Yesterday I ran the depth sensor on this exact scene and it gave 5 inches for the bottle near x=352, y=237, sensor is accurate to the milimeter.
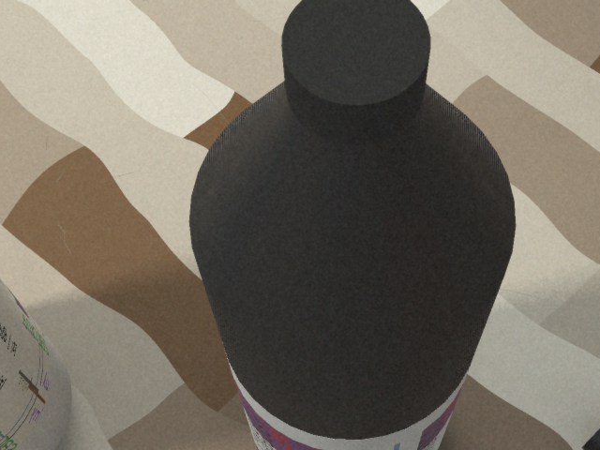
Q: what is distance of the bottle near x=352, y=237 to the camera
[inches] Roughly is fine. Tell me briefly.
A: The bottle near x=352, y=237 is at a depth of 5 inches.
